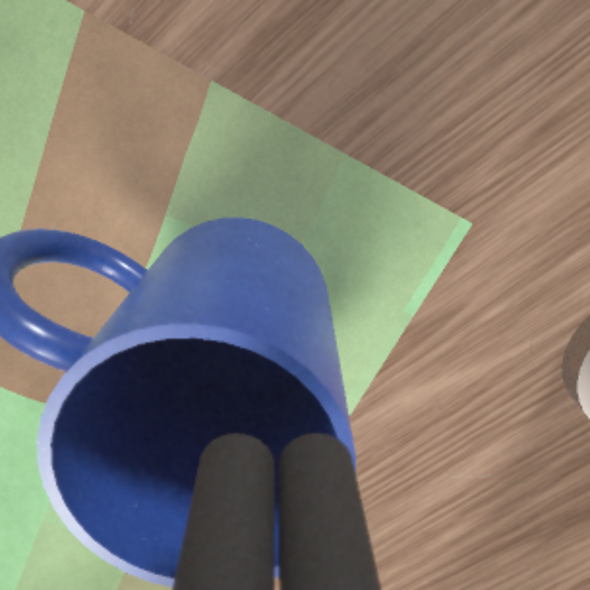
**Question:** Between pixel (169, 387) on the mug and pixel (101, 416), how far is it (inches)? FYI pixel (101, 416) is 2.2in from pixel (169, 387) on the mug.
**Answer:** 2.2in

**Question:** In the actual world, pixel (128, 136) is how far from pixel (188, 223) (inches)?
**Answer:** 1.4in

